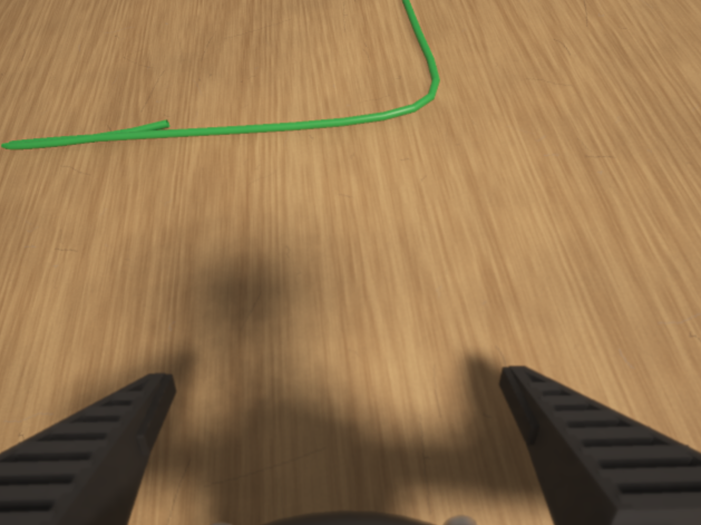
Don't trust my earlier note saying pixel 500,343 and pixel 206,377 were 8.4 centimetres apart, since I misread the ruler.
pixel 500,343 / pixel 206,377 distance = 9.7 centimetres.
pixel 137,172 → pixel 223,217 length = 5.3 centimetres.
